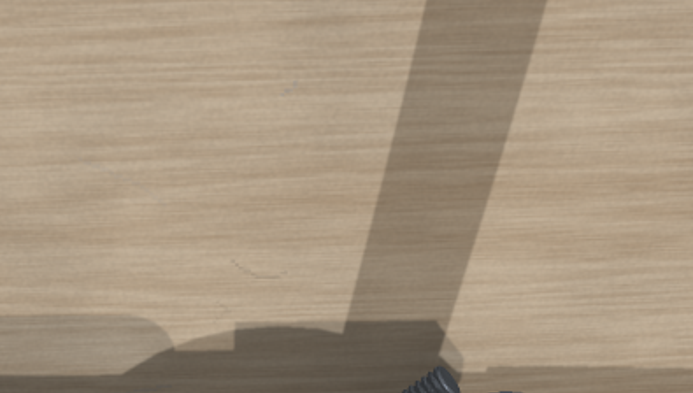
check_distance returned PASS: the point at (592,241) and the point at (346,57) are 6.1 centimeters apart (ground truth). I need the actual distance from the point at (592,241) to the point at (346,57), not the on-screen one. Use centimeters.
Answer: Straight line: 6.1 cm.
